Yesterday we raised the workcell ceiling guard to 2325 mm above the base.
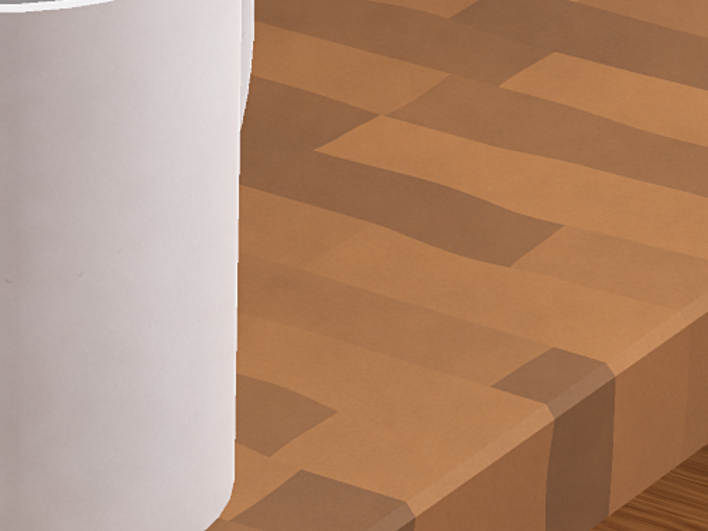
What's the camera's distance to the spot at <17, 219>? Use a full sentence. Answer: The z-distance from the camera to the spot at <17, 219> is 948 mm.
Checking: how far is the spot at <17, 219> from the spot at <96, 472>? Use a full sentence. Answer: Going straight from the spot at <17, 219> to the spot at <96, 472> covers 46 mm.
